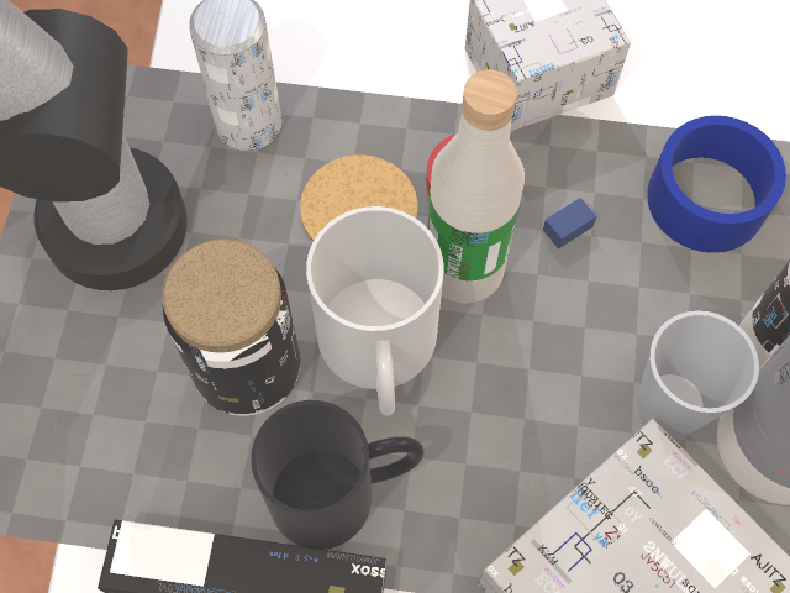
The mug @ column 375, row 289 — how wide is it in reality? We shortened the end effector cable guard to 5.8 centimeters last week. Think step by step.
Depth ≈ 71.0 cm
Endpoints: (311, 303), (438, 317)
Apparent size = √((438 − 311)² + (317 − 303)²) = 128 px
Focal length ≈ 1090 px
Physical size = depth × apparent size / focal length = 71.0 × 128 / 1090 = 8.3 cm
